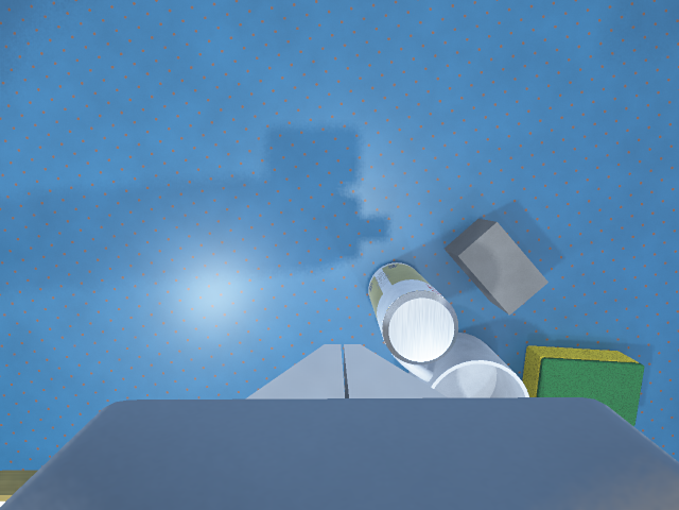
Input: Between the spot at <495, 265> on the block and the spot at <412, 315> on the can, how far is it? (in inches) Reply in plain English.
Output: Roughly 4.8 inches.
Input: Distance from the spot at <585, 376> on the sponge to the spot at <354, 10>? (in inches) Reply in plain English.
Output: 15.5 inches
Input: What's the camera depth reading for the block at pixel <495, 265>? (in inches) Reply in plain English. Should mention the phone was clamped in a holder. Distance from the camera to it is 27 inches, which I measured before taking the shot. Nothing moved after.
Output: It's 27 inches away.
